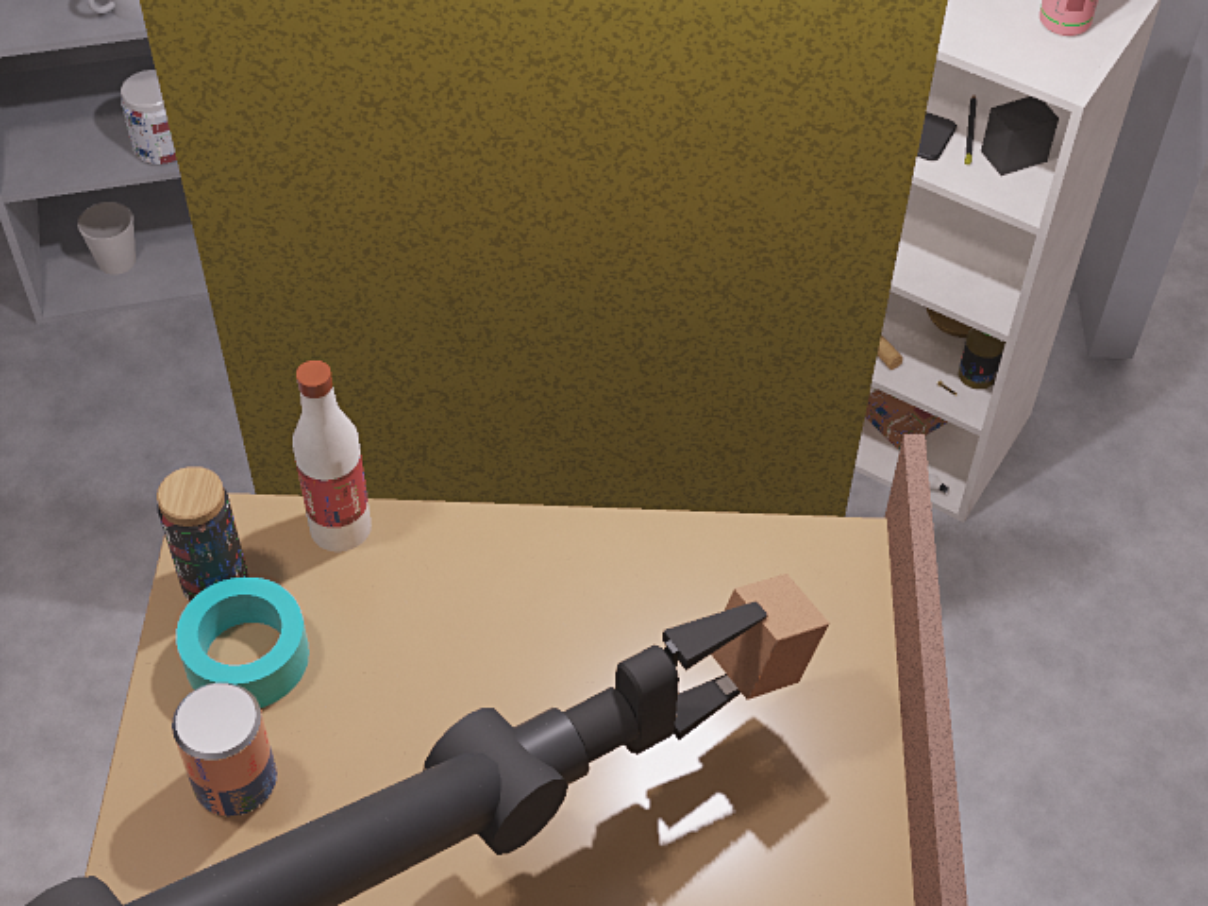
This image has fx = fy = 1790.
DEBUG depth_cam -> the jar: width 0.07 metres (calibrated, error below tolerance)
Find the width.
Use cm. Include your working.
Physical span = 7.0 cm (from the question)
Answer: 7.0 cm
